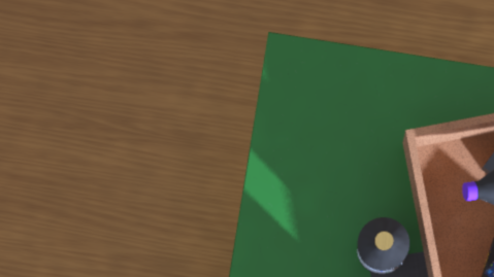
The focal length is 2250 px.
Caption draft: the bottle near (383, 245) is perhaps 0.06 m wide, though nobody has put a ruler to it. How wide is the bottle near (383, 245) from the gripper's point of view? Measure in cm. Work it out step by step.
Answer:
Depth: about 379.1 cm
Edges: (357, 245), (408, 245)
Span in pixels = 408 - 357 = 51 px
Real span = depth * span in pixels / focal length = 379.1 * 51 / 2250 = 8.6 cm
